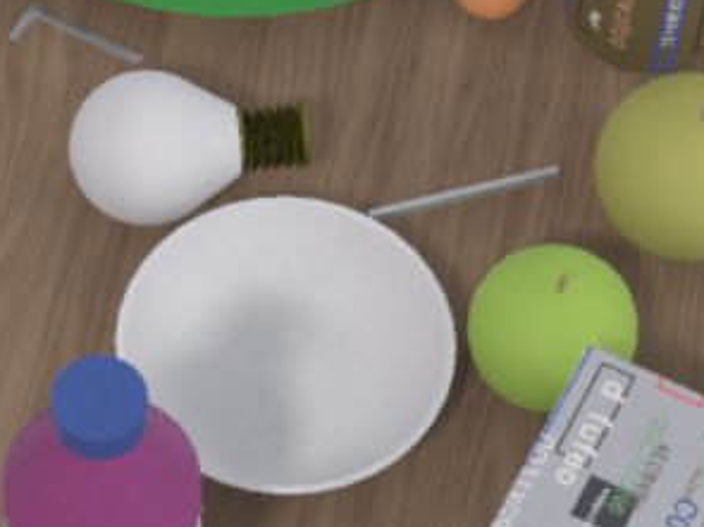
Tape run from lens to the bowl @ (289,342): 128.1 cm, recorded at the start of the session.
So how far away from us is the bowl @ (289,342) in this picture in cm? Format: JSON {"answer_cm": 128.1}
